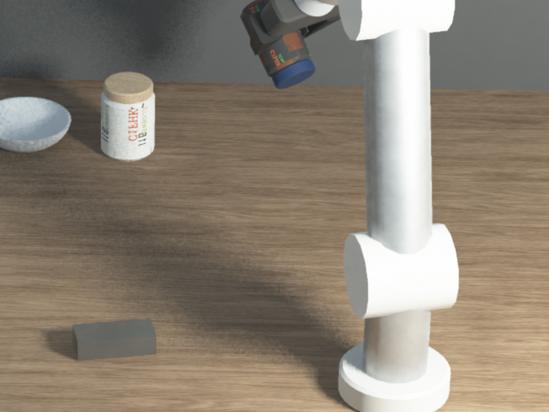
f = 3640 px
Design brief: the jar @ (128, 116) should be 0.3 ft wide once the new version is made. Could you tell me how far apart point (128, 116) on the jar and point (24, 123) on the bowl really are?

0.6 ft

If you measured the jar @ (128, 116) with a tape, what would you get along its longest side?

0.4 ft

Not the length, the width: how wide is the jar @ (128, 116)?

0.2 ft

